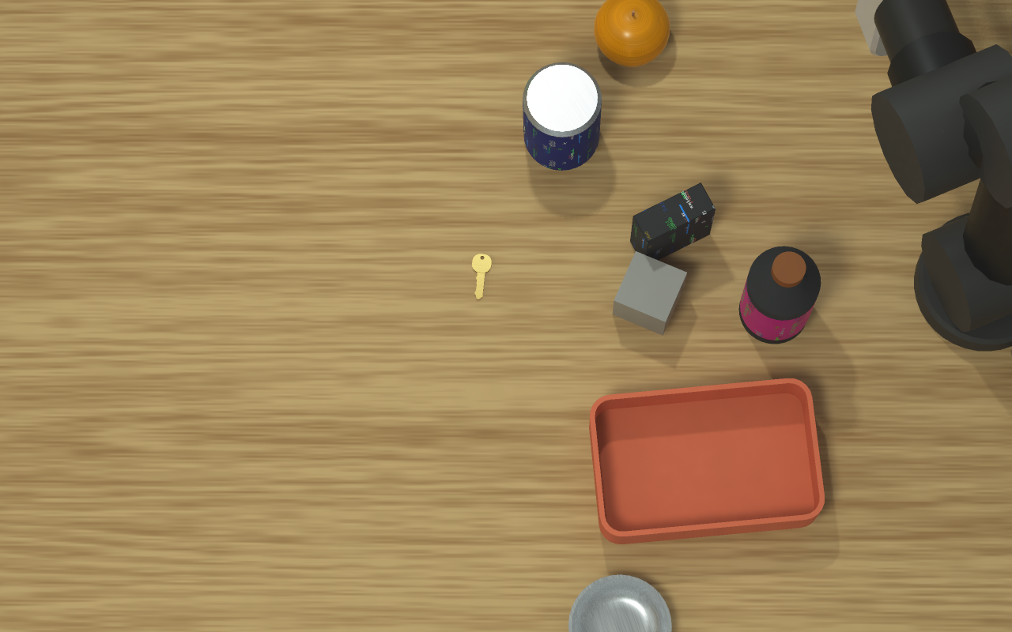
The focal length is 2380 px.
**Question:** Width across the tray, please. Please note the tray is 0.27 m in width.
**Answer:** 0.27 m

